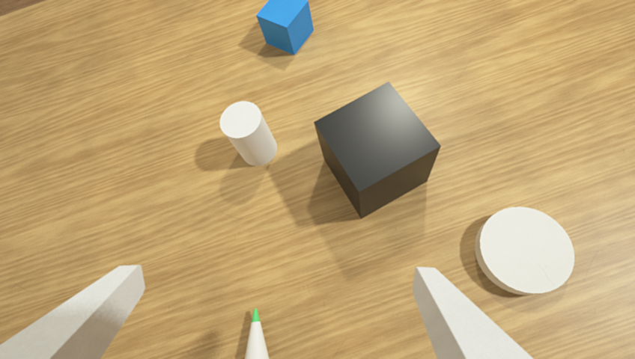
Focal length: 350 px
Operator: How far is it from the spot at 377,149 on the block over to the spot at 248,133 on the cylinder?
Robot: 8.8 centimetres
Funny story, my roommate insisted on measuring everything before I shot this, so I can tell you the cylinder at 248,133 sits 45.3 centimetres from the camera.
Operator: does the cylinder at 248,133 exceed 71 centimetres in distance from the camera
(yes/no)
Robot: No
